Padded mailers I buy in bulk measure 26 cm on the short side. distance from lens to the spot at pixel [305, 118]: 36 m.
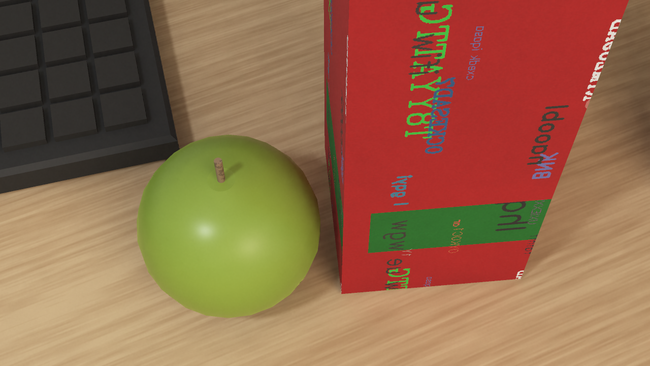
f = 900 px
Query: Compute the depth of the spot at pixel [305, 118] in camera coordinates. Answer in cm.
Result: About 36 cm, going by the photo. Is 36 m a typo?
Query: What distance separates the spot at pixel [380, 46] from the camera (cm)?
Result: 21 cm
